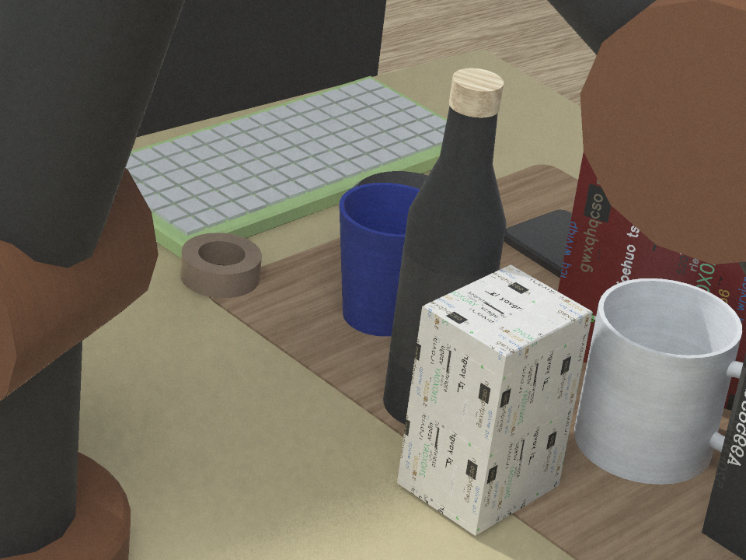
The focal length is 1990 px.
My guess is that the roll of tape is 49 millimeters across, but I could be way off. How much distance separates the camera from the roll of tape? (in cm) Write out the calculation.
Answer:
Real size ~ 5.3 cm
Edges: (181, 262), (260, 268)
Apparent size = sqrt((260 - 181)**2 + (268 - 262)**2) = 79 px
Distance = focal length * real size / apparent size = 1990 * 5.3 / 79 = 133.5 cm
